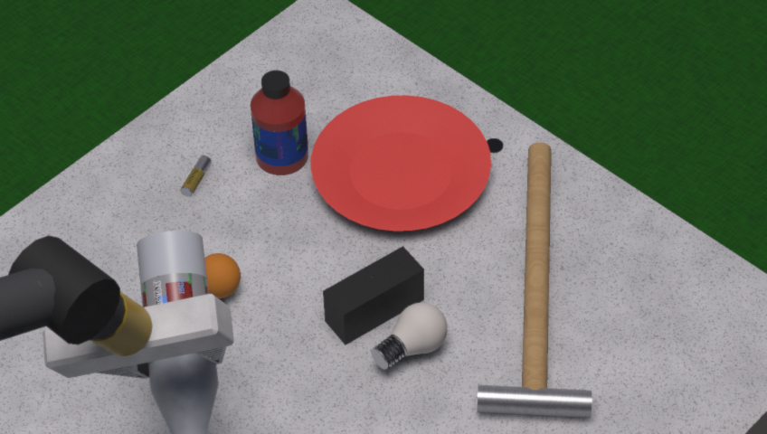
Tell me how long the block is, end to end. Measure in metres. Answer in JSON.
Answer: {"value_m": 0.11}
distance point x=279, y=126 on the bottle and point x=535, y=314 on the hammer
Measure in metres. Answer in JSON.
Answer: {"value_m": 0.34}
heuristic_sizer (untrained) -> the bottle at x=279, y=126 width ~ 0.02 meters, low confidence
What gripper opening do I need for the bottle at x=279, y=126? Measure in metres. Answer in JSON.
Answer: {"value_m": 0.06}
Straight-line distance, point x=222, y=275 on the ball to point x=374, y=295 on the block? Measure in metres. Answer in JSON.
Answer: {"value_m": 0.16}
